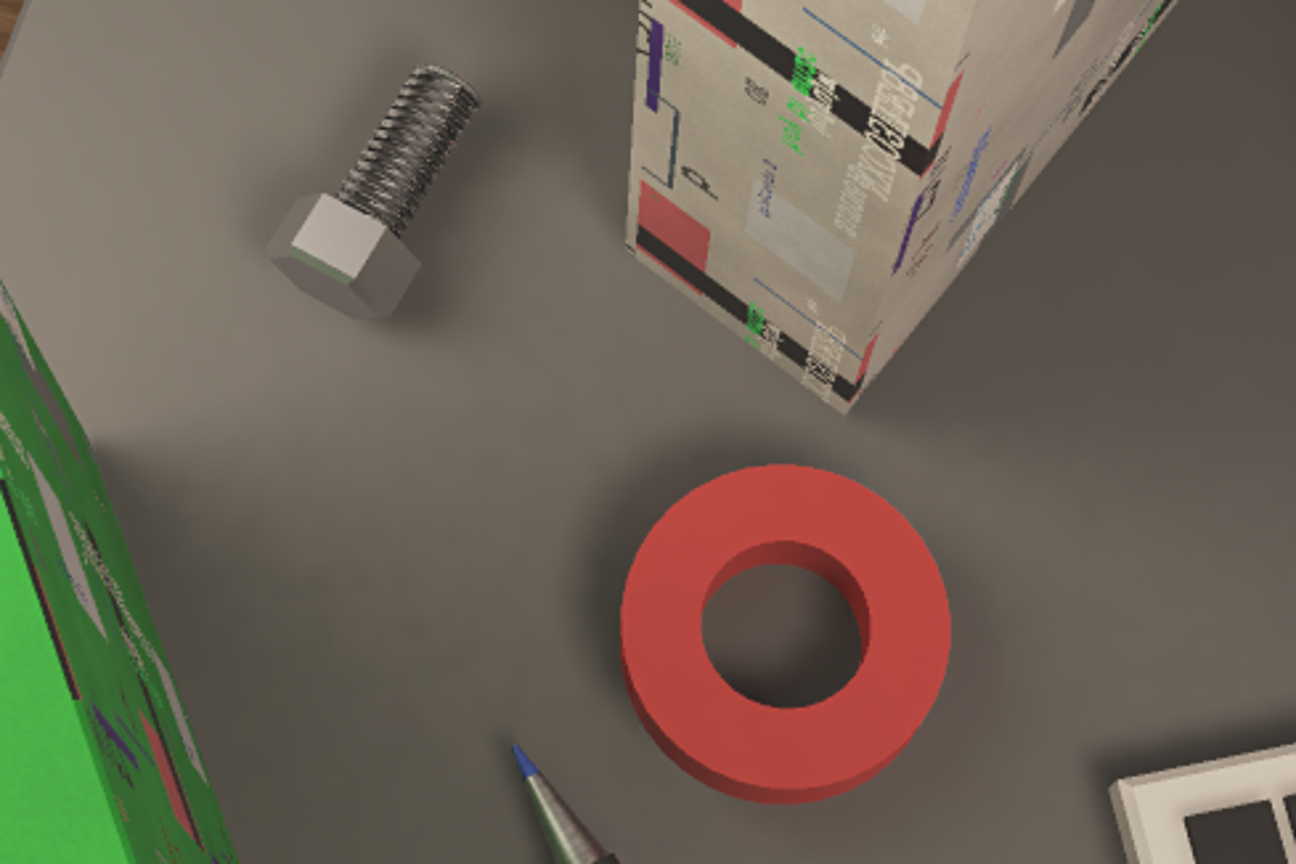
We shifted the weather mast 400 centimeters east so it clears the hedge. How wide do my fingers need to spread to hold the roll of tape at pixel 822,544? In reality, the roll of tape at pixel 822,544 is 6.1 centimeters wide.
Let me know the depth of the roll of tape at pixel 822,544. The roll of tape at pixel 822,544 is at a depth of 57 centimeters.
